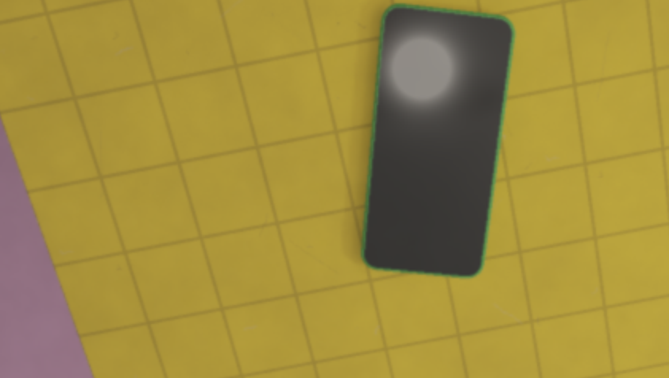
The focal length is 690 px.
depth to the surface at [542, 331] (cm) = 40.8
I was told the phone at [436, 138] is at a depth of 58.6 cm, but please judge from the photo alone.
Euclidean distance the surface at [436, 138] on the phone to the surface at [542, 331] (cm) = 13.7
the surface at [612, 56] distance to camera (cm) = 36.9
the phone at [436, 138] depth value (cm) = 38.2
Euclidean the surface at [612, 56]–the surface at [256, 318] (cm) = 25.7
